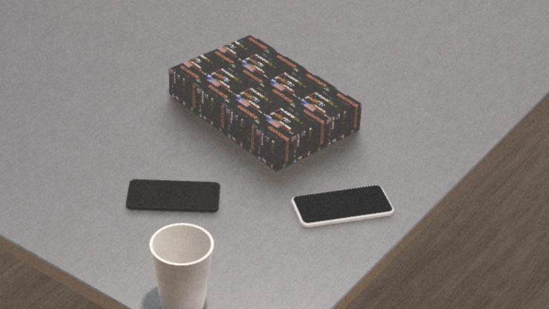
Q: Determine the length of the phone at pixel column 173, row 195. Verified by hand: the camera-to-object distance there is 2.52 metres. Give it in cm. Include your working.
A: Distance ≈ 252.0 cm (your figure)
Edge pixels: (127, 194), (219, 197)
Size in pixels = √((219 - 127)² + (197 - 194)²) = 92 px
Focal length ≈ 1190 px
Actual size = distance × size in pixels / focal length = 252.0 × 92 / 1190 = 19.5 cm
